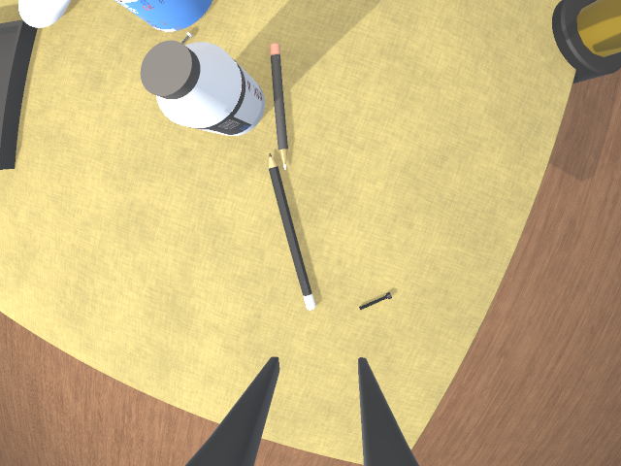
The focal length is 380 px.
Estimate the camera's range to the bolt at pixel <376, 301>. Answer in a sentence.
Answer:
The camera is separated from the bolt at pixel <376, 301> by 13.1 inches.
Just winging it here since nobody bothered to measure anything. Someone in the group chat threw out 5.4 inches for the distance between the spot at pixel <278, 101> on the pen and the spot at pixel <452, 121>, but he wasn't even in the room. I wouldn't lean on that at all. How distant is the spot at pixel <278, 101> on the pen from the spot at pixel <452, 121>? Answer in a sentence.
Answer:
The distance from the spot at pixel <278, 101> on the pen to the spot at pixel <452, 121> is 5.9 inches.
